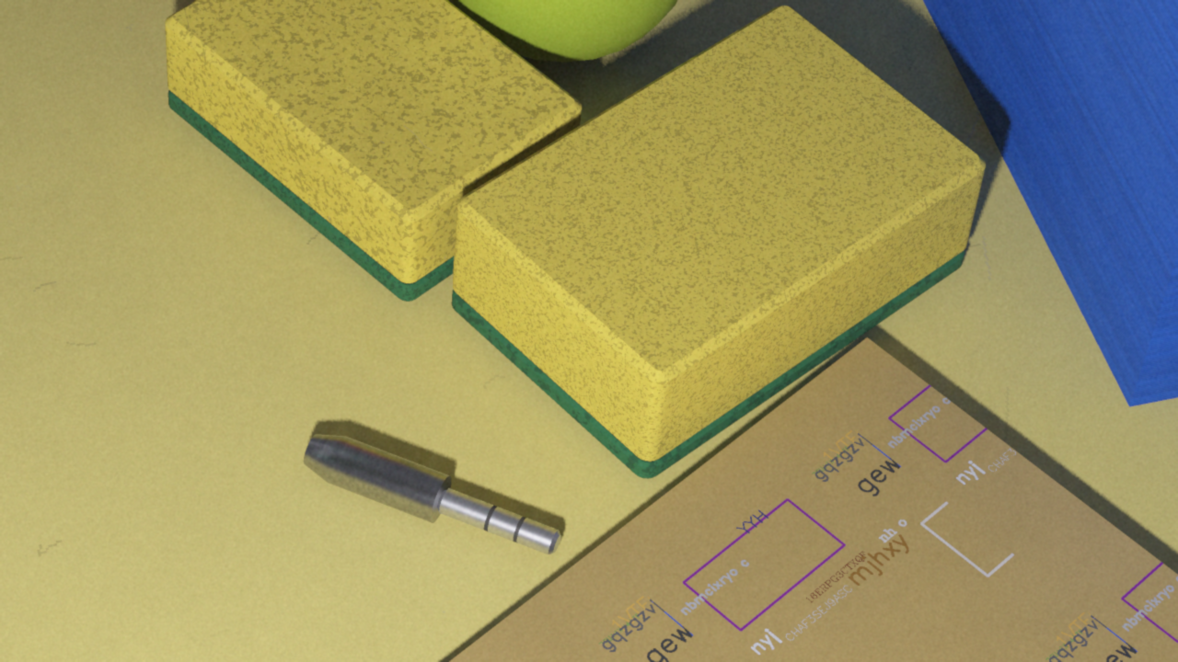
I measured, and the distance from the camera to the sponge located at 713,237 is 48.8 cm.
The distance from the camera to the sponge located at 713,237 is 48.8 cm.
